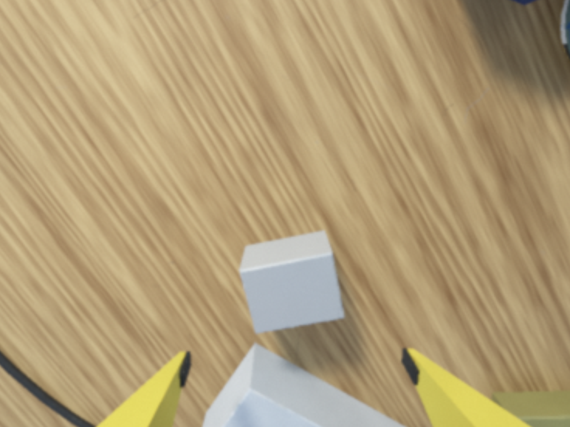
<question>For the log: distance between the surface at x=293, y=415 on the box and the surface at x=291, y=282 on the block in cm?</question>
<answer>~7 centimeters</answer>
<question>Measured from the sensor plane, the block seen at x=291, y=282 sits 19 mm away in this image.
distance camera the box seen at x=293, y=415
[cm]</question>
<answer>~21 centimeters</answer>
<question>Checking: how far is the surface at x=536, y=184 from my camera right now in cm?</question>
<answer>~22 centimeters</answer>
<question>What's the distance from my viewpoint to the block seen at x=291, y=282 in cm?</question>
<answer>I think there's been a mix-up: it looks like 19 centimeters, not 19 mm.</answer>
